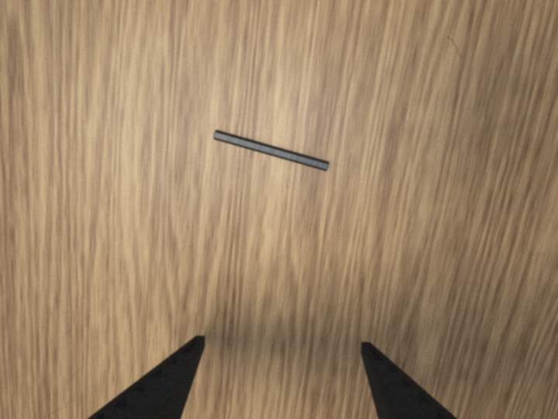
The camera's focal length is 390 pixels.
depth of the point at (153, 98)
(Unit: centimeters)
14.4 cm
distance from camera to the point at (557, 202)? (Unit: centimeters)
14.2 cm
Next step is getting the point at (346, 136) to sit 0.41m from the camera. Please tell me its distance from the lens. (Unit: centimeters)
14.2 cm
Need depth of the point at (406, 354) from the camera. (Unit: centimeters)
15.9 cm
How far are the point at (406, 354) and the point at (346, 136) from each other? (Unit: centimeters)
9.1 cm
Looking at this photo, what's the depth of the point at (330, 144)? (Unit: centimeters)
14.3 cm
